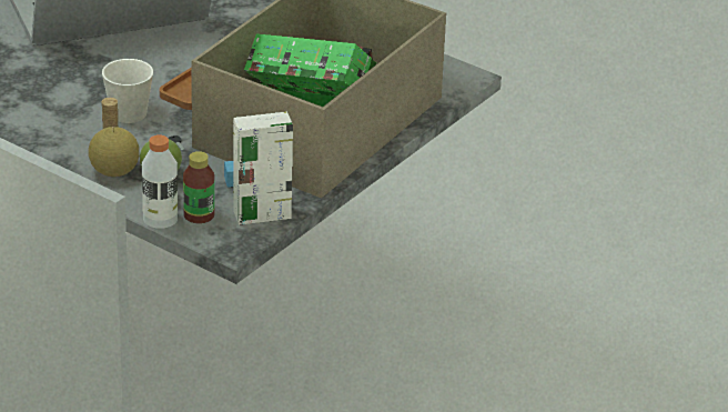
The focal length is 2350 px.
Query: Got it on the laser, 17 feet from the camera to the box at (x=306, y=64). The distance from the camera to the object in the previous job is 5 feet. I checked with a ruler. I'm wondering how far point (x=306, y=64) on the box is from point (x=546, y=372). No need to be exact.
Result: 4 feet
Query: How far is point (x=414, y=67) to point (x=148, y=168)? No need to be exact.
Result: 2 feet
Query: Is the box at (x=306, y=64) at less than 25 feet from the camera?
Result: yes
